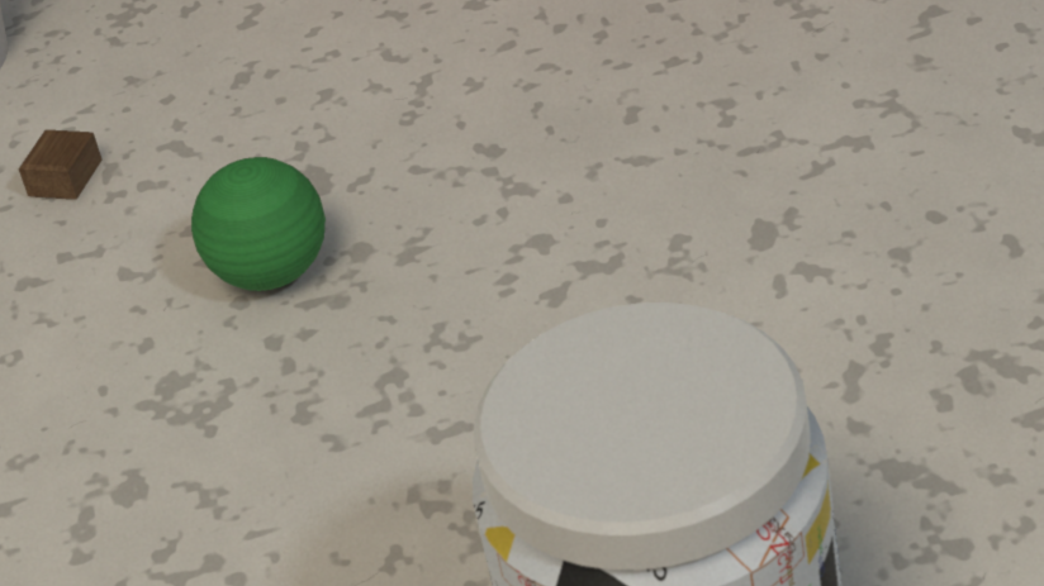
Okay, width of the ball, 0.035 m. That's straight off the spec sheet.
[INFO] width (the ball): 0.035 m
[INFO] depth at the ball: 0.647 m
